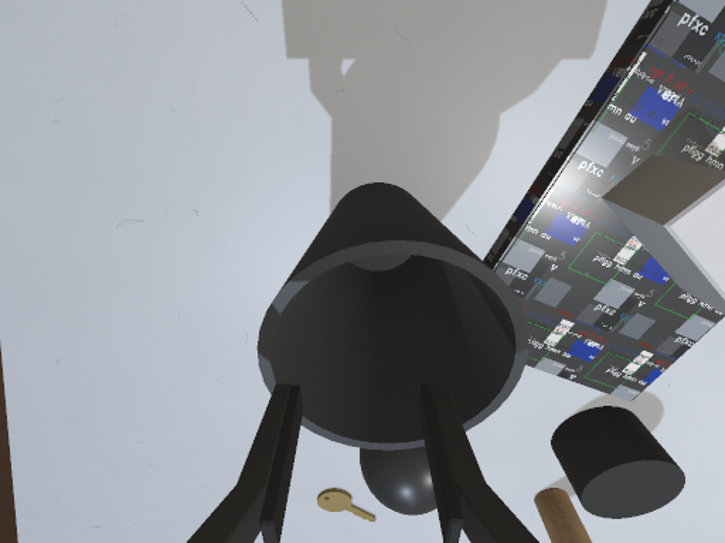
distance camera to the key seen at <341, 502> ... 27 cm
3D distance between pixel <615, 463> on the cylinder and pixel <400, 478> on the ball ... 12 cm
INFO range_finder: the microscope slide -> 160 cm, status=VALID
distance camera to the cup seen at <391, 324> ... 14 cm
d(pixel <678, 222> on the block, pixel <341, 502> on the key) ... 27 cm
